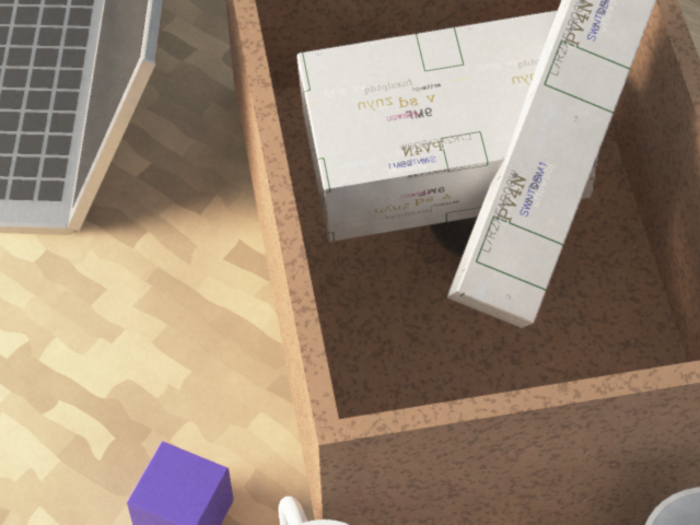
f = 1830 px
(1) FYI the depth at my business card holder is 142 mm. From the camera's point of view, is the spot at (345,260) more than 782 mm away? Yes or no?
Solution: yes
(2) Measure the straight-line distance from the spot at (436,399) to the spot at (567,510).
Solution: 125 mm
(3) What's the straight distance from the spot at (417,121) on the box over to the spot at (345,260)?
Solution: 174 mm
